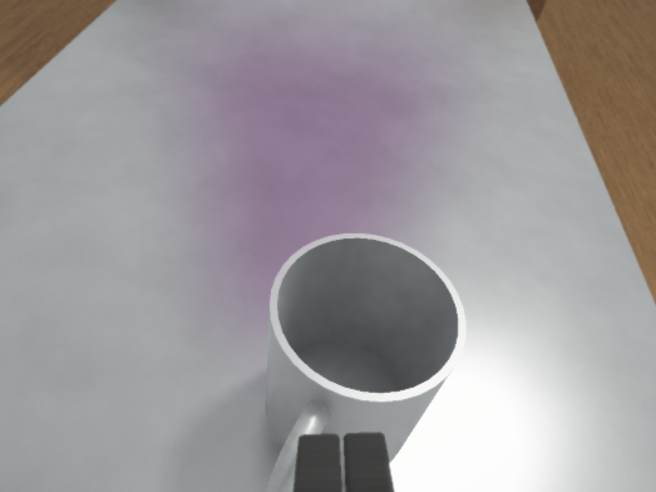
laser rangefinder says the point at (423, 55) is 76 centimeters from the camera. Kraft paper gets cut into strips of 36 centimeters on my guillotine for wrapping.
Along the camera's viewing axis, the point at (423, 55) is 76 centimeters out.
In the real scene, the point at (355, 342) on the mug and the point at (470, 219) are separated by 21.4 centimeters, point to point.
